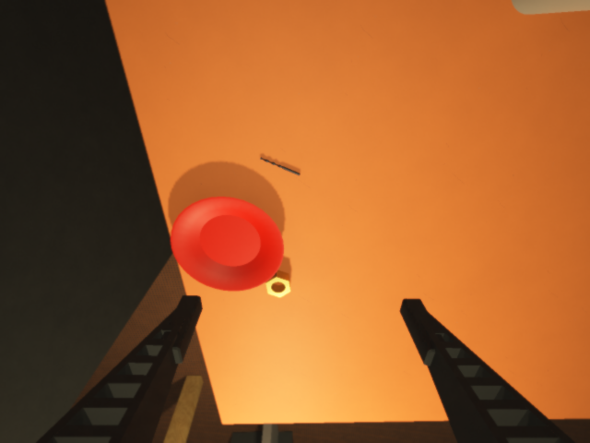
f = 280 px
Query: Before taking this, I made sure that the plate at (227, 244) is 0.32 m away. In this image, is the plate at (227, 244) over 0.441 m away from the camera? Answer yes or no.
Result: no
